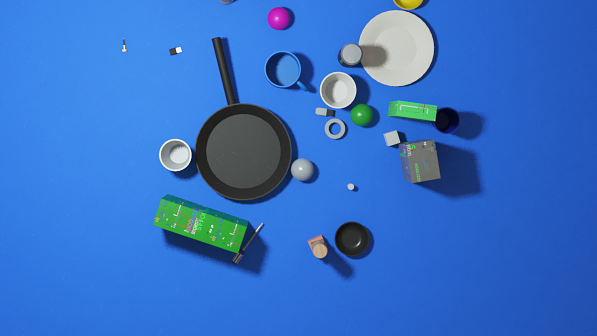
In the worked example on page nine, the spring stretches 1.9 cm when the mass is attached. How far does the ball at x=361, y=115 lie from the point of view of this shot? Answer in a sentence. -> The depth of the ball at x=361, y=115 is 264 cm.
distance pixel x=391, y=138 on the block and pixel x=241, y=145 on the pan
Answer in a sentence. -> In the real scene, pixel x=391, y=138 on the block and pixel x=241, y=145 on the pan are separated by 37 cm, point to point.
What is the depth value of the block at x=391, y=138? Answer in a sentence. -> The camera sees the block at x=391, y=138 at a depth of 266 cm.
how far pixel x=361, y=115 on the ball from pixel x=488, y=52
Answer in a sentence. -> The straight-line distance between pixel x=361, y=115 on the ball and pixel x=488, y=52 is 36 cm.
